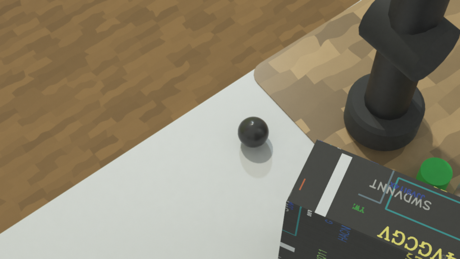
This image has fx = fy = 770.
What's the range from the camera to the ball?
0.72m
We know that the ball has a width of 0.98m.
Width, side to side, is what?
About 0.03m, going by the photo. Is 0.98m a typo?
